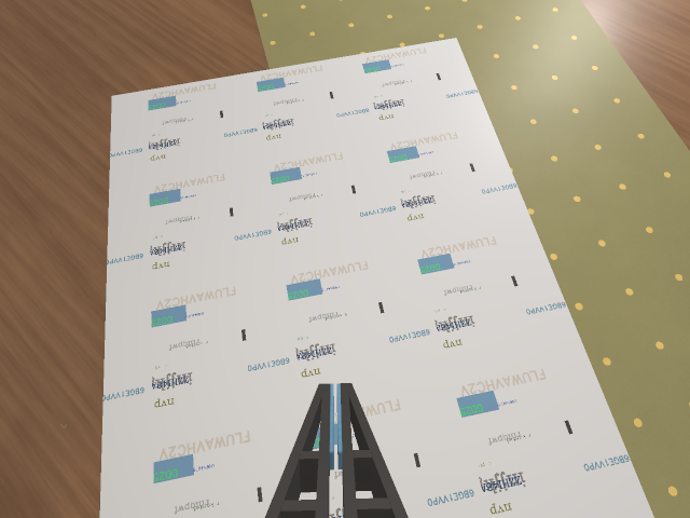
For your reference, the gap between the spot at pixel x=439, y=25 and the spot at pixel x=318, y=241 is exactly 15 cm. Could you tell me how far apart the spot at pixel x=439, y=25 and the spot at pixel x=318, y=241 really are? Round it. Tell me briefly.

15 cm, as you mentioned.

